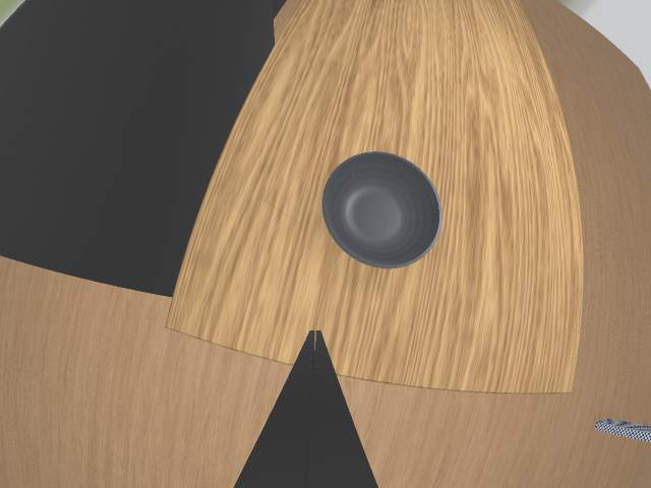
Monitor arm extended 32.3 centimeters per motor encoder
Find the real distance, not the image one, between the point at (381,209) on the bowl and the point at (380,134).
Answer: approx. 10 centimeters
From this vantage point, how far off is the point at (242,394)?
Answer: approx. 99.5 centimeters
